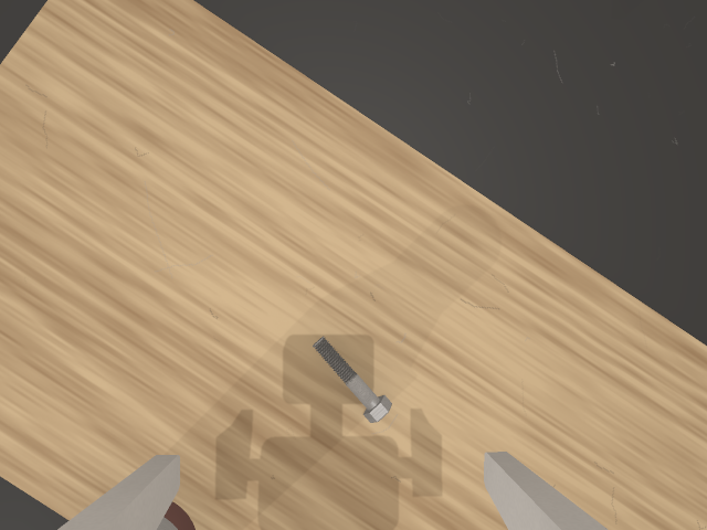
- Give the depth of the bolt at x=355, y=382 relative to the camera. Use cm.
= 23.4
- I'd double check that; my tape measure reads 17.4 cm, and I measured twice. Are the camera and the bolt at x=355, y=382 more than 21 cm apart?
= No.
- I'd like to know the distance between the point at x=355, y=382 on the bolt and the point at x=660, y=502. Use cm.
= 12.9
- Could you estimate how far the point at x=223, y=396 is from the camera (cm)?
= 17.9
